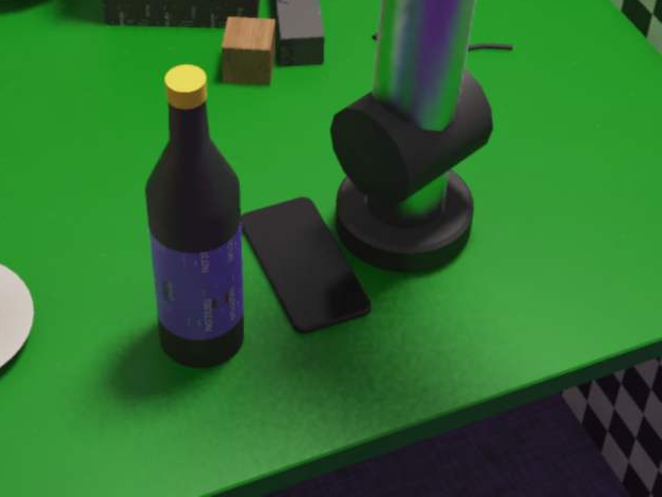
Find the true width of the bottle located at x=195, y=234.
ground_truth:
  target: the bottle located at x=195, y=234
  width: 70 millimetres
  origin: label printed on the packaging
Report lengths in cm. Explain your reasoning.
Physical size = 7.0 cm (from the question)
So the width is 7.0 cm.
